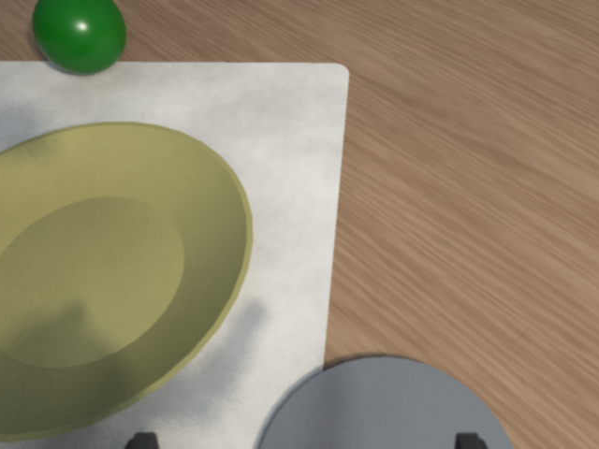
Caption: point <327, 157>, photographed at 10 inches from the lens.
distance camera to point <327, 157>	10 inches
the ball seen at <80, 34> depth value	10.8 inches
